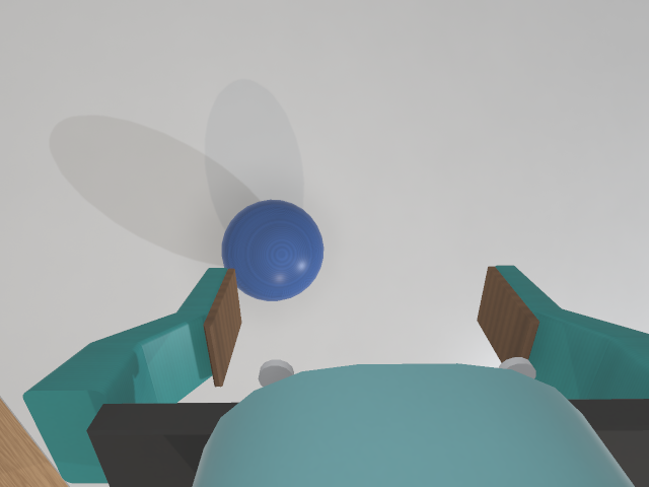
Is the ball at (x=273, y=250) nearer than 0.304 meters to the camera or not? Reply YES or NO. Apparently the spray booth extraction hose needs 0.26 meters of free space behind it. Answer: YES
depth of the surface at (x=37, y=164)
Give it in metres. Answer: Roughly 0.242 meters.
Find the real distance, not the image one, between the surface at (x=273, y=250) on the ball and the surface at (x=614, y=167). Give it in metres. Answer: Close to 0.357 meters.
